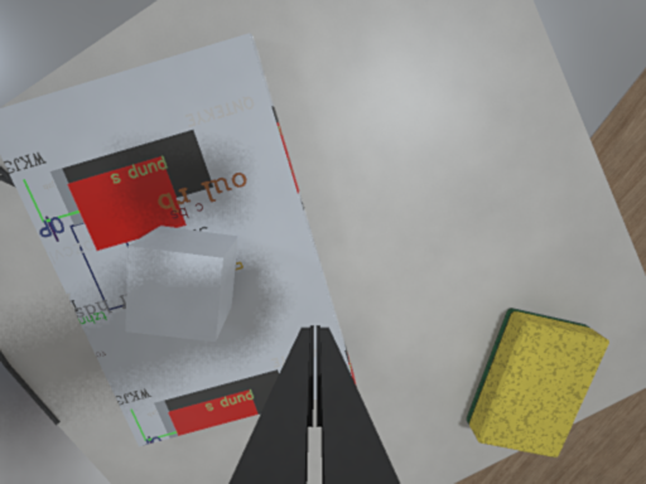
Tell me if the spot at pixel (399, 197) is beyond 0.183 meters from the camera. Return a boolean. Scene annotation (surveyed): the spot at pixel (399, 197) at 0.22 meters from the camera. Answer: true
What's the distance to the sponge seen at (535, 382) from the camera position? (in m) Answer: 0.227 meters
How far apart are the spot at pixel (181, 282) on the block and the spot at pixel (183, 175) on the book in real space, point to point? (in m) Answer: 0.057 meters
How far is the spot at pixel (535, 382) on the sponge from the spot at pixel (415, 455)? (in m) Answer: 0.089 meters
